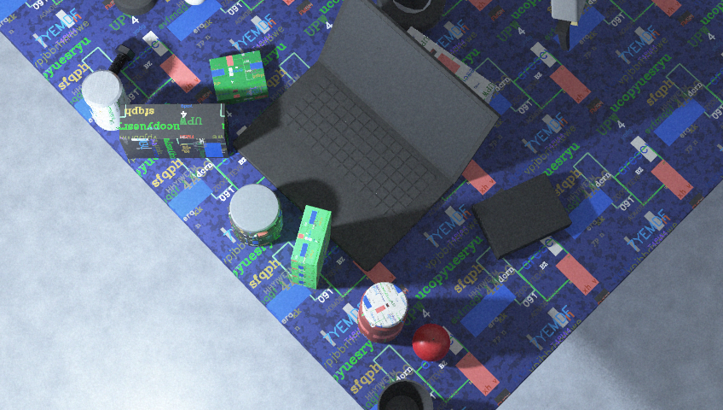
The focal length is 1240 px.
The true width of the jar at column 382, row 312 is 7 cm.
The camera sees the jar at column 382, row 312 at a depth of 192 cm.
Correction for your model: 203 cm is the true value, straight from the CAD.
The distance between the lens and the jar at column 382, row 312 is 203 cm.
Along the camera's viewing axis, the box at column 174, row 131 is 214 cm out.
